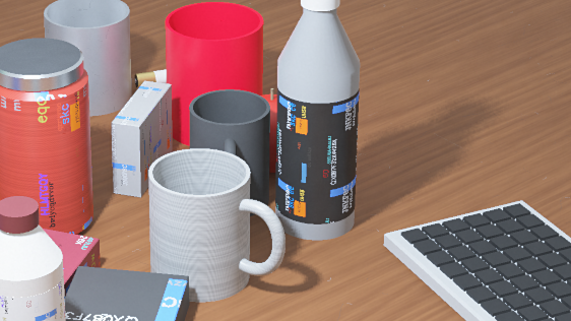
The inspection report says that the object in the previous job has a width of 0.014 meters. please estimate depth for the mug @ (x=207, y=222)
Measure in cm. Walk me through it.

Actual size ≈ 10.2 cm
Opposite edges: (149, 226), (280, 223)
Size in pixels = √((280 - 149)² + (226 - 223)²) = 131 px
Focal length ≈ 1750 px
Depth = focal length · actual size / size in pixels = 1750 · 10.2 / 131 = 136.3 cm
